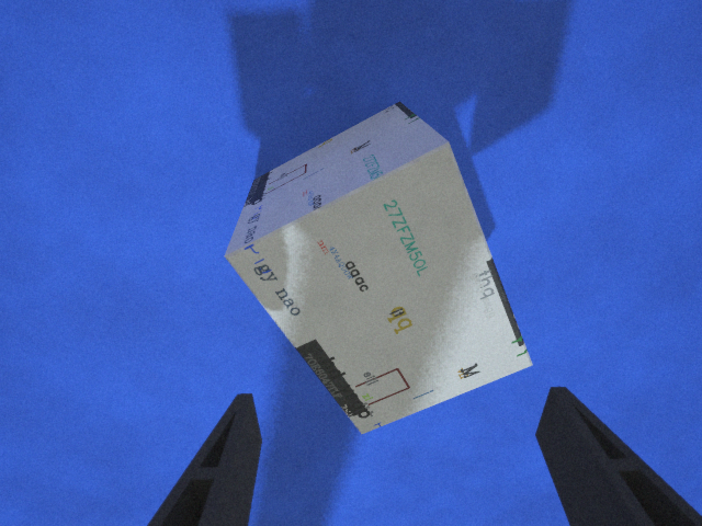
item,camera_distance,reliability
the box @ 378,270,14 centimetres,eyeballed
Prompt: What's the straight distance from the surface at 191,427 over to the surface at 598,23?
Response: Roughly 28.9 centimetres.

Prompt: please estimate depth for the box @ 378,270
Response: Estimated at 12.5 centimetres.

